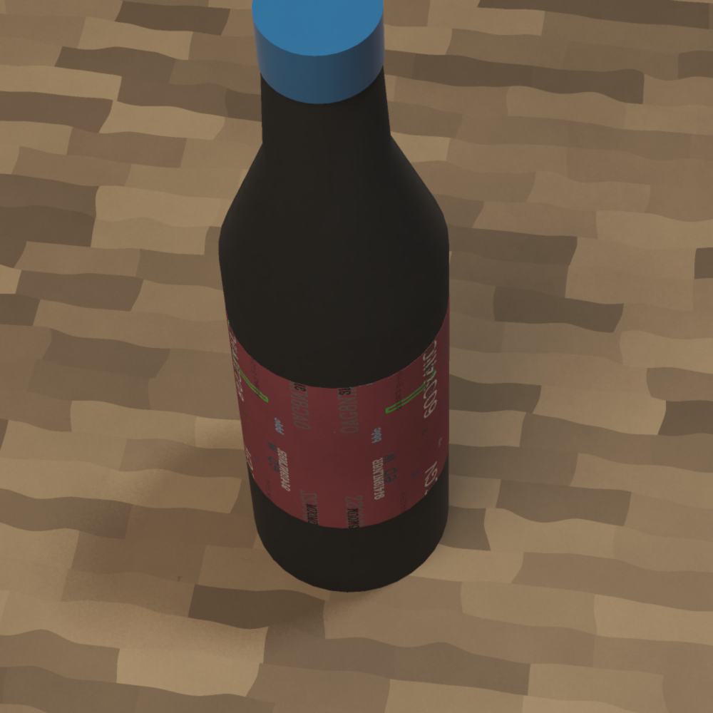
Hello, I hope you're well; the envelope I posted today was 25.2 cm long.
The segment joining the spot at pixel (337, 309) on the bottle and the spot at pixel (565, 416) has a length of 17.1 cm.
